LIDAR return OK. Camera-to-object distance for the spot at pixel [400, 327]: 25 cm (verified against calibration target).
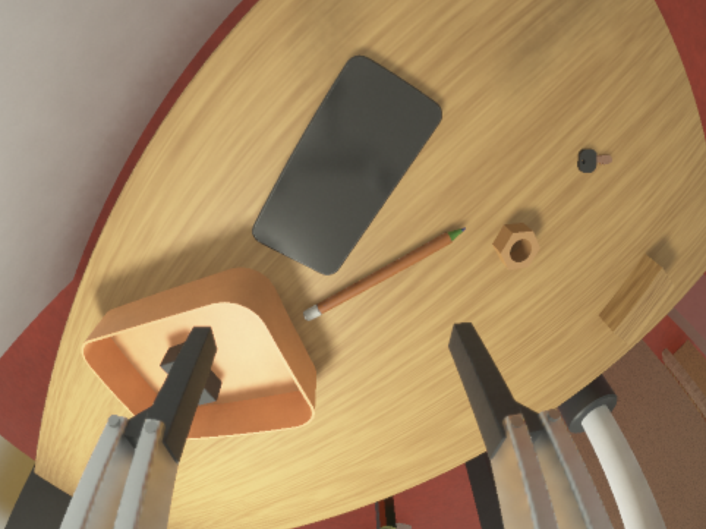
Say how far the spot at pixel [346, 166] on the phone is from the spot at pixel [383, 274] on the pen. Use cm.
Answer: 7.4
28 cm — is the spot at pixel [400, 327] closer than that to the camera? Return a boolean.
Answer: True
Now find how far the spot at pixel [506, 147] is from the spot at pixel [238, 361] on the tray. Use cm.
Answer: 25
